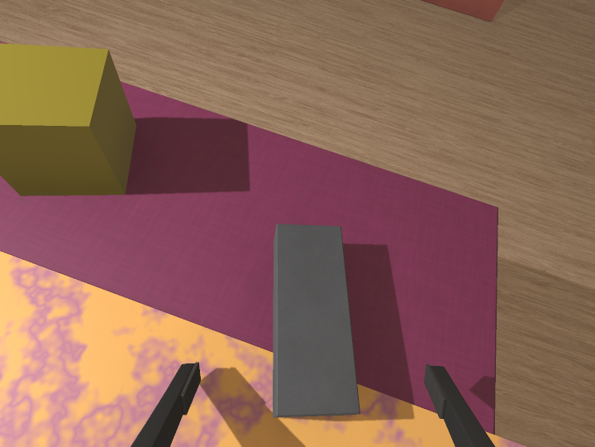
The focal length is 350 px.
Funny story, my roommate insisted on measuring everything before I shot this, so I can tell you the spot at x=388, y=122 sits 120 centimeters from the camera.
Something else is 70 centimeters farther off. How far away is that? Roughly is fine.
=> 190 centimeters.
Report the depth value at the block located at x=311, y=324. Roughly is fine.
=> 17 centimeters.
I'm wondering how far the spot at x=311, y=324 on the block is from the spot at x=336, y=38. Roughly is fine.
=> 147 centimeters.
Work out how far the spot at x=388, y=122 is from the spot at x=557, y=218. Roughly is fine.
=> 60 centimeters.
